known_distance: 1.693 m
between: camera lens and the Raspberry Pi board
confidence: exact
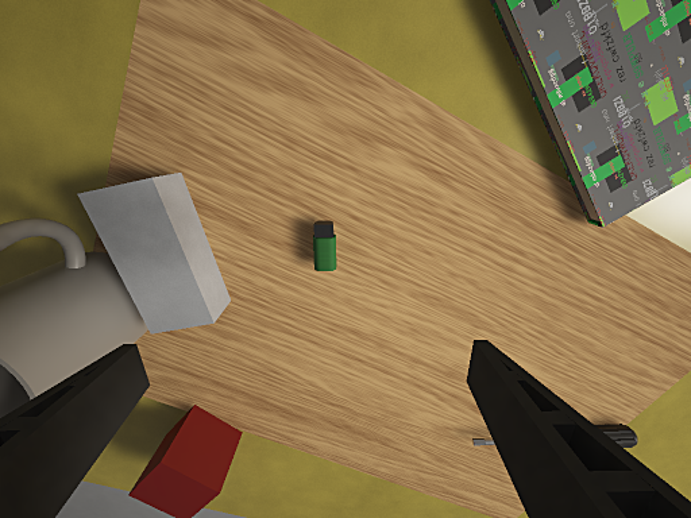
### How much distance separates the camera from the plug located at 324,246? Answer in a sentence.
It's roughly 0.193 m from the lens.

